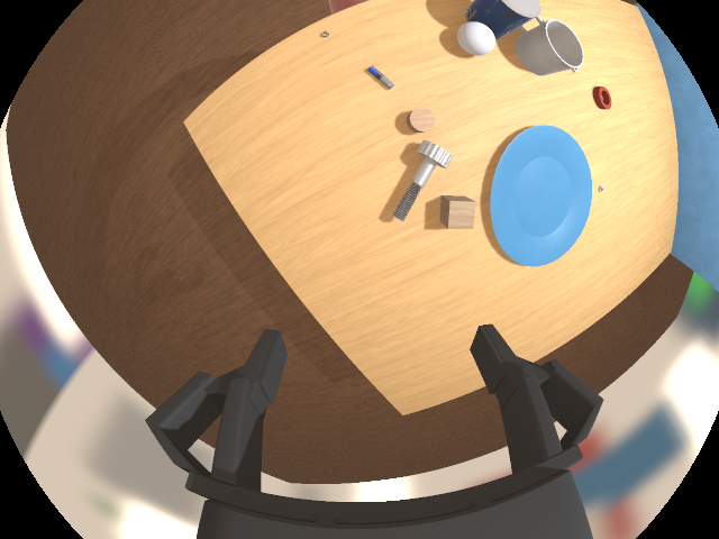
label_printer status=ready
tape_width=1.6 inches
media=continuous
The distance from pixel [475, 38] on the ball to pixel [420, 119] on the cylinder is 6.1 inches.
